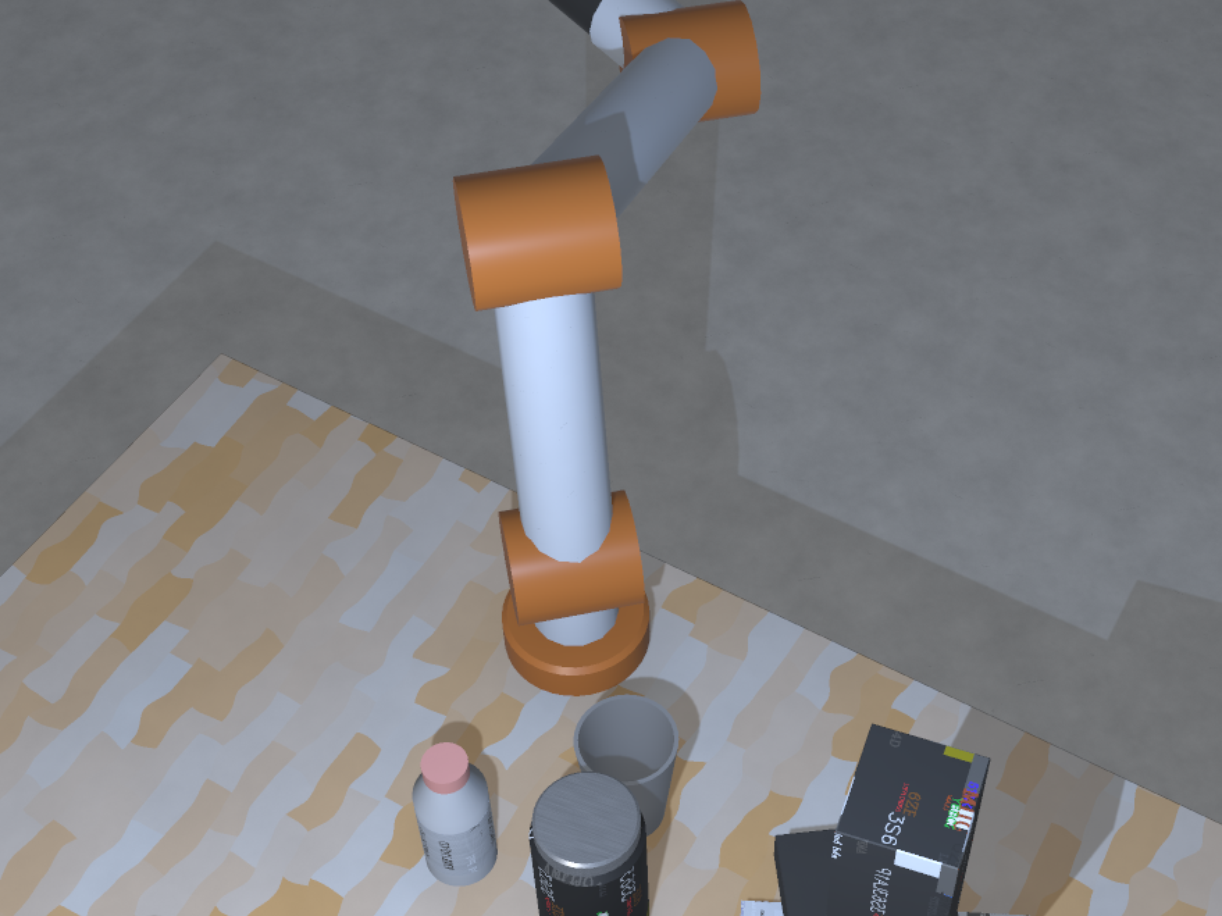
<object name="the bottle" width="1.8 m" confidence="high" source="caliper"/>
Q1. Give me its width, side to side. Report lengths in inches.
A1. That 1.8 m doesn't fit this picture. I'd estimate 1.8 inches.

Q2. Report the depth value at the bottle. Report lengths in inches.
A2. Around 49.7 inches

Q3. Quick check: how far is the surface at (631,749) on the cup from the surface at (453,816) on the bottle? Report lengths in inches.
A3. Around 5.7 inches

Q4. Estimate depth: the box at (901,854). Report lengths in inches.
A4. Around 40.9 inches

